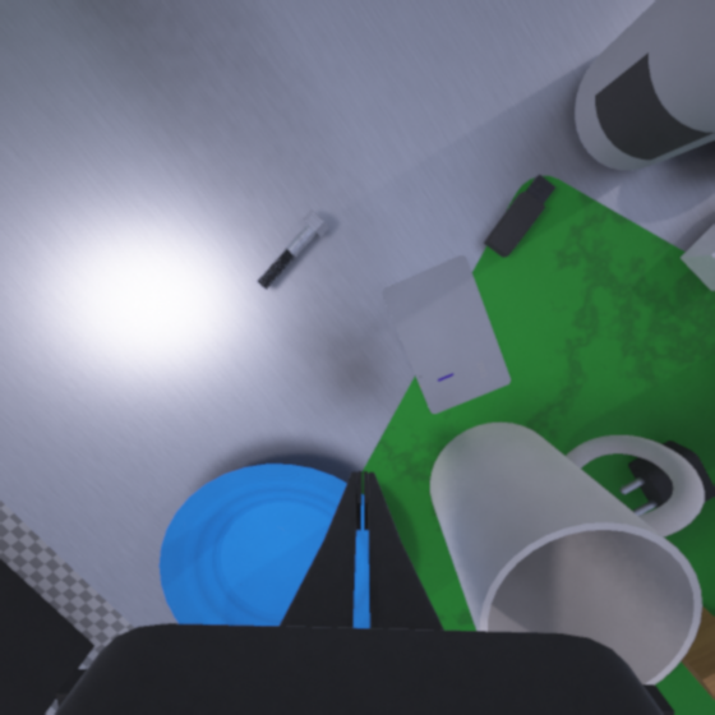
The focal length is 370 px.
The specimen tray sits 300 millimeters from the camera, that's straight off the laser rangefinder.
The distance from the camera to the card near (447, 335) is 225 millimeters.
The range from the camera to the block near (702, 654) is 243 millimeters.
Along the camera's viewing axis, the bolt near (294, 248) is 207 millimeters out.
